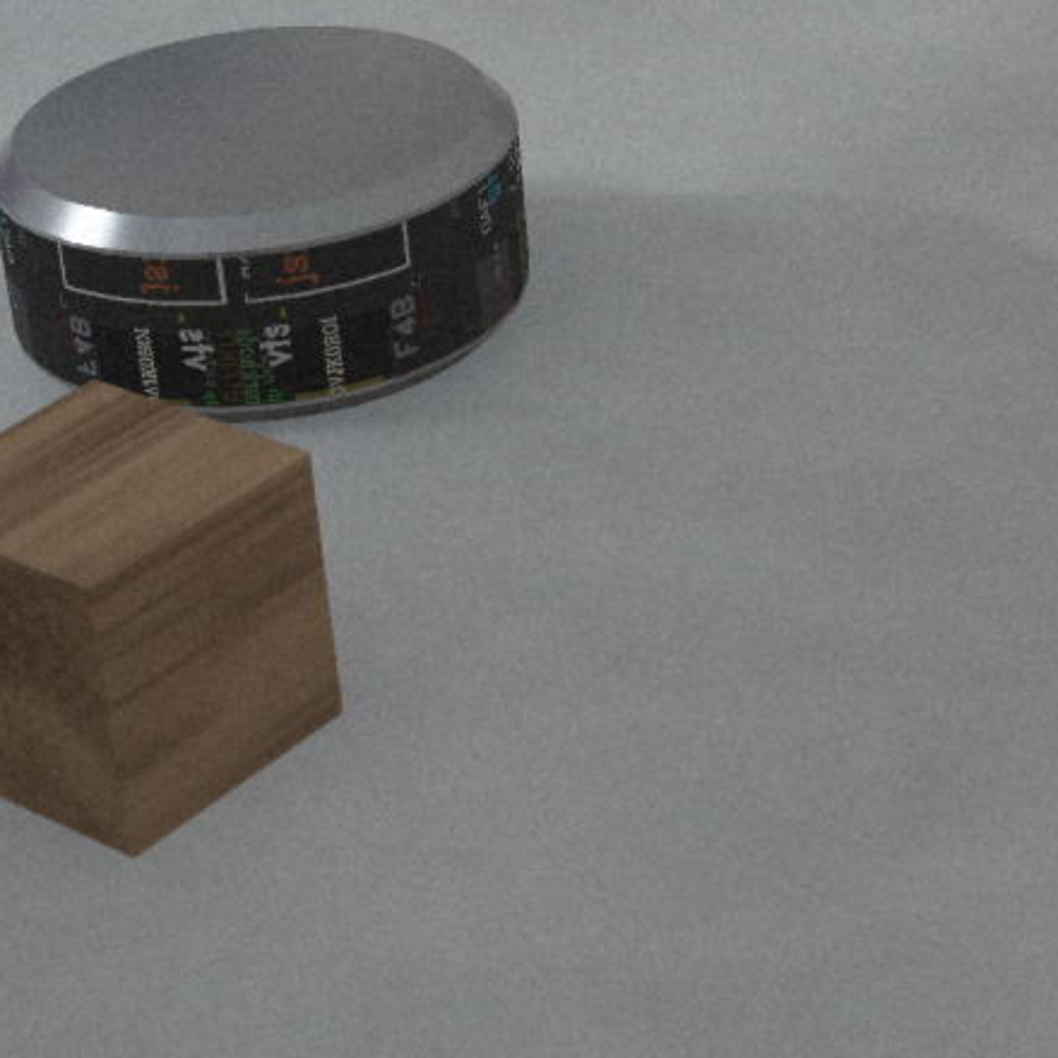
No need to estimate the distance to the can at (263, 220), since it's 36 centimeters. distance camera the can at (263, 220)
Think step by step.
Distance = 36.0 cm (from the question)
So the depth is 36.0 cm.
